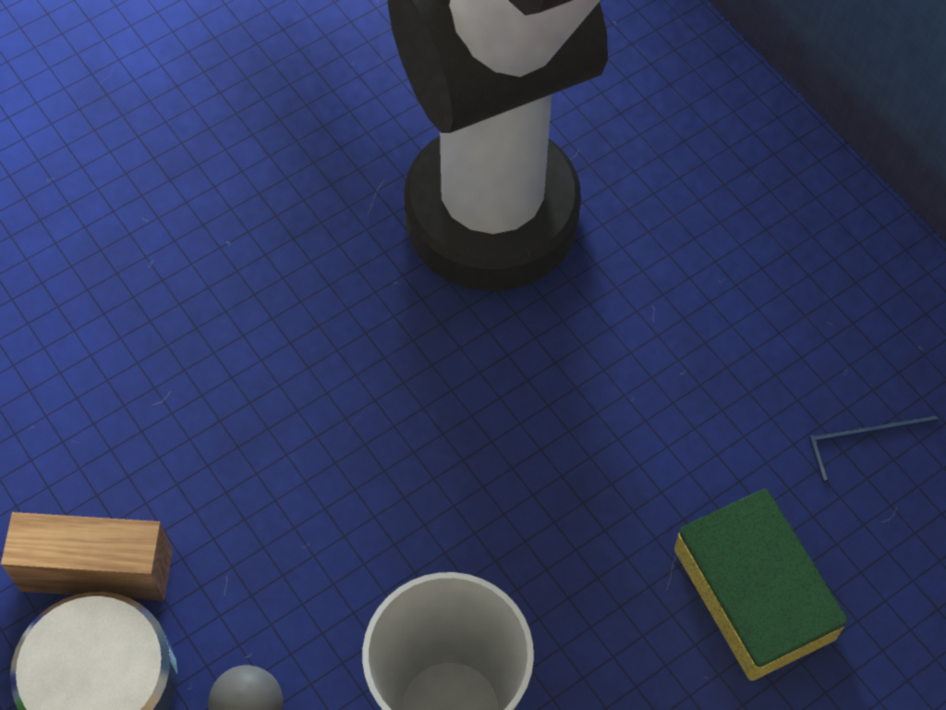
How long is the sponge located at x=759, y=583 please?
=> ~0.091 metres.
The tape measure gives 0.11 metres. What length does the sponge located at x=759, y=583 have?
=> 0.11 metres.
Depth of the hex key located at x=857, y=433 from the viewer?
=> ~1.164 metres.
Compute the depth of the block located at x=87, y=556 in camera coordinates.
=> ~1.067 metres.
